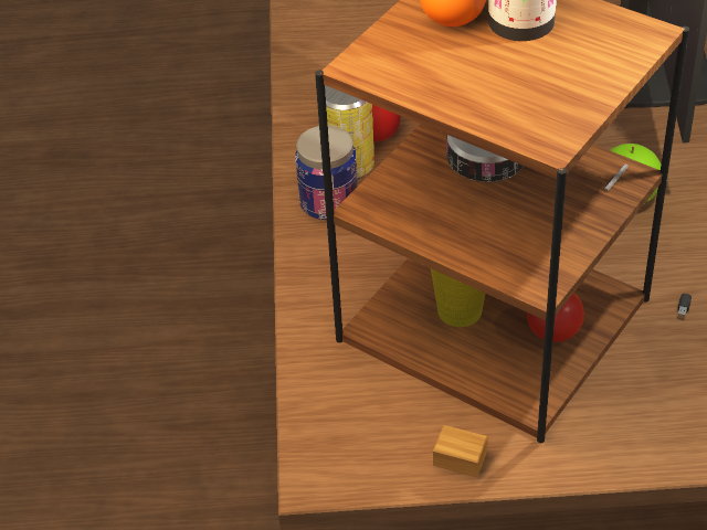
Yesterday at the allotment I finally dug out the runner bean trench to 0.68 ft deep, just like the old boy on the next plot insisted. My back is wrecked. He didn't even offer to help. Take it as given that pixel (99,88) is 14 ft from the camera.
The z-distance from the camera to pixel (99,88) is 14 ft.
